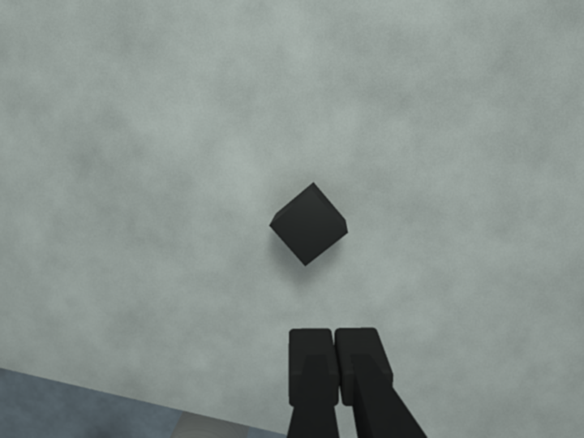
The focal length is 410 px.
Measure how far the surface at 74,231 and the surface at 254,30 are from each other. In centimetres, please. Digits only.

17.2

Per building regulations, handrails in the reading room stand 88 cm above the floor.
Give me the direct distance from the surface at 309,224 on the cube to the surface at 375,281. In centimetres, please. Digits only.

6.8

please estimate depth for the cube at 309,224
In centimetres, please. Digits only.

22.2

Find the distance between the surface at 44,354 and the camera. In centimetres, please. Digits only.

29.2

